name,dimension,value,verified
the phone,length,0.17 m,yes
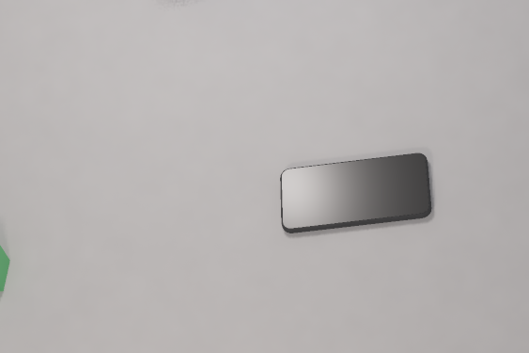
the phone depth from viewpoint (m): 2.13
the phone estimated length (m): 0.17
